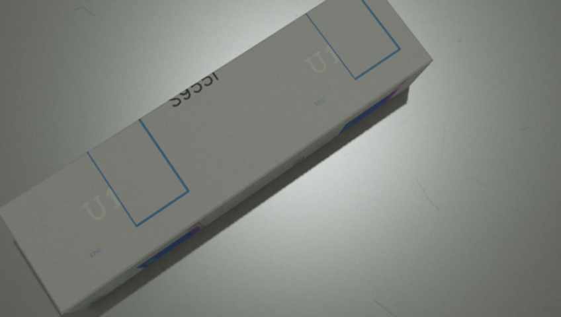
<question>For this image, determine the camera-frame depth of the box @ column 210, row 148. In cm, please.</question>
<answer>22.9 cm</answer>
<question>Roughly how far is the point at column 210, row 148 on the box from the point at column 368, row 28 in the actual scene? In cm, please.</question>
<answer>8.7 cm</answer>
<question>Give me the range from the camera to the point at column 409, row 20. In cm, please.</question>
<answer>28.6 cm</answer>
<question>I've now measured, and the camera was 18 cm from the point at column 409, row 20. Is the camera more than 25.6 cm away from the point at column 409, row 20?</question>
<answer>no</answer>
